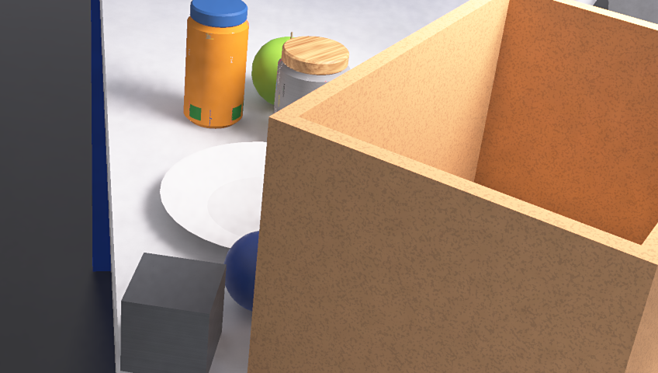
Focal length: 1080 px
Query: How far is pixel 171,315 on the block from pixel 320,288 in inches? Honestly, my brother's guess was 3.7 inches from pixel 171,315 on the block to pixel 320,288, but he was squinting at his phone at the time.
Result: 4.6 inches
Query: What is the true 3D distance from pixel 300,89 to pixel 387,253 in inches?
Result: They're about 16.6 inches apart.
